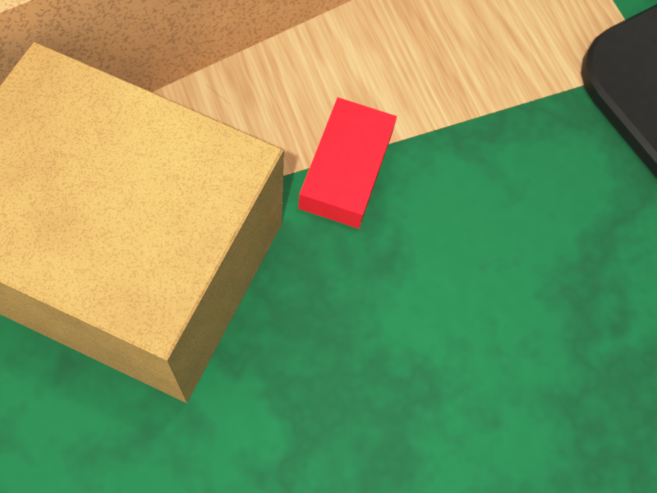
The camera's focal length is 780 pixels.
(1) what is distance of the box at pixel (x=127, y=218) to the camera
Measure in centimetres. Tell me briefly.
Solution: Close to 24.1 centimetres.
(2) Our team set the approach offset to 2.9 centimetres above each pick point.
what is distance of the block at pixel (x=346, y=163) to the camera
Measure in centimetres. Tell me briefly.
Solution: I'd estimate 30.9 centimetres.
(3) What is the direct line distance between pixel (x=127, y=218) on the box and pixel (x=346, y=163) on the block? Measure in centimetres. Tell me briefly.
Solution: Somewhere around 10 centimetres.
